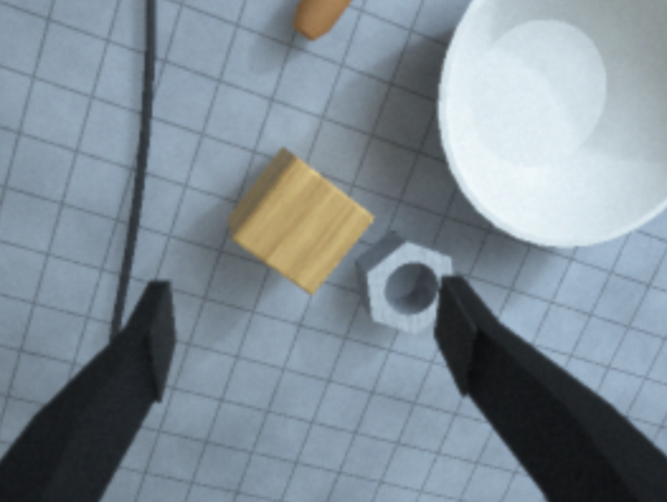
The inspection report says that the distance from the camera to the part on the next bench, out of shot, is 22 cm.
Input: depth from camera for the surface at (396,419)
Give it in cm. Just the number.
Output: 28.9
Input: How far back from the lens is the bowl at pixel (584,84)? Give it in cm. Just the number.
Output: 25.4
